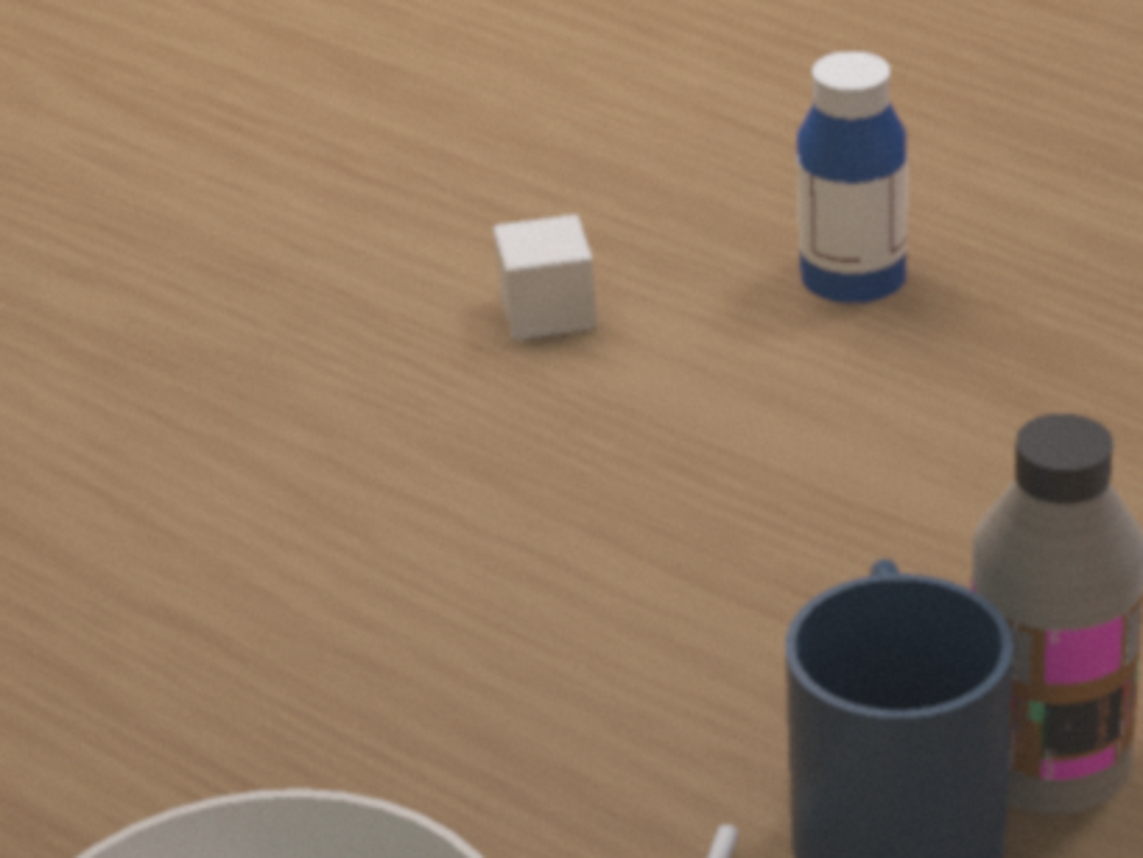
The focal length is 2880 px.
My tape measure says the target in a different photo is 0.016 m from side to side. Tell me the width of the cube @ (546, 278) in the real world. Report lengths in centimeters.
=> 3.5
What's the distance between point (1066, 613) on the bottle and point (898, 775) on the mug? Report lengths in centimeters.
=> 7.4
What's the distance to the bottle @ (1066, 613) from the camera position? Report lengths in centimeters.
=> 88.5
